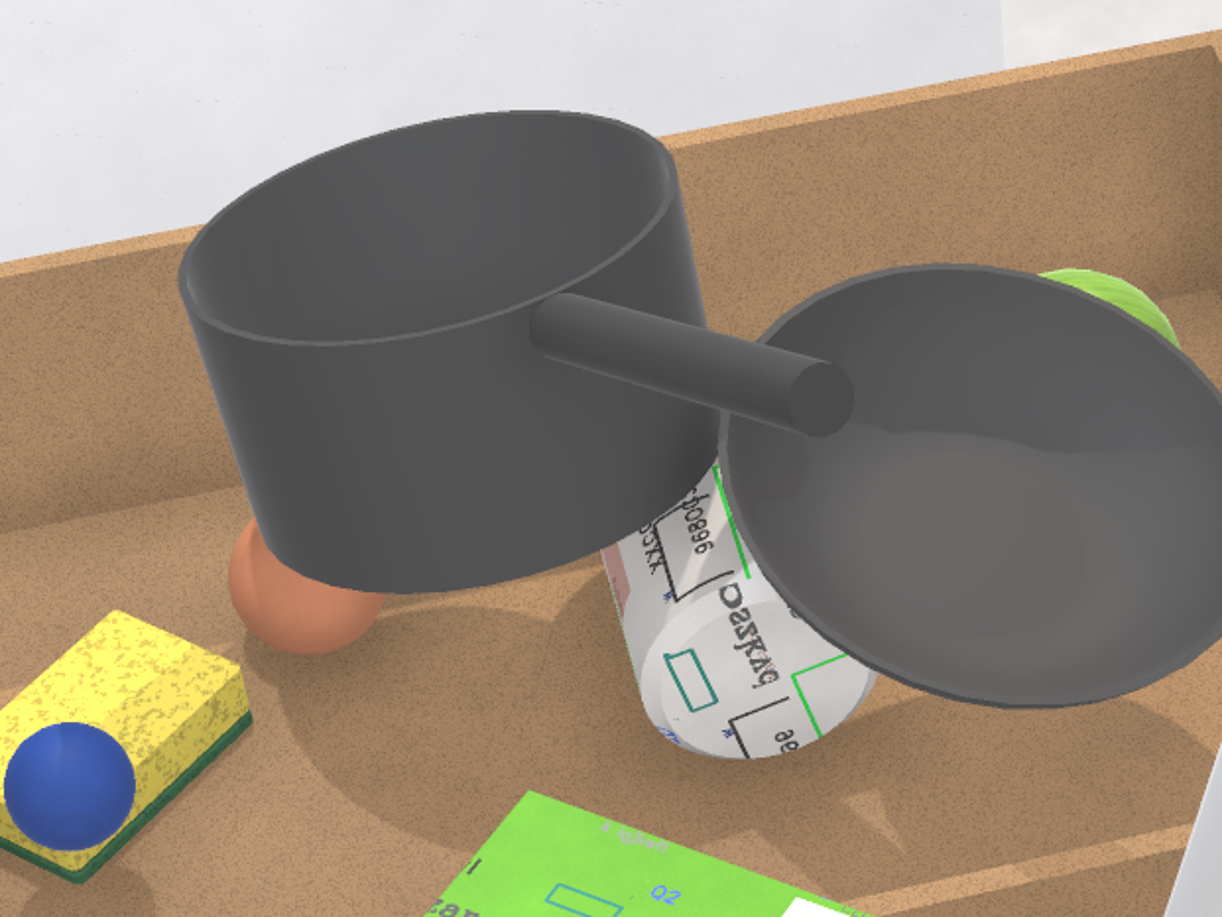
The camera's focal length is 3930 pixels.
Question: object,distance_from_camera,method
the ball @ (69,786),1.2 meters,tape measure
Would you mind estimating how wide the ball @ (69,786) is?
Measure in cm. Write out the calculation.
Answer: Distance = 120.0 cm, as given
Edges: (23, 832), (115, 740)
Size in the image = √((115 − 23)² + (832 − 740)²) = 130 px
Actual size = distance × size in the image ÷ focal length = 120.0 × 130 ÷ 3930 = 4.0 cm
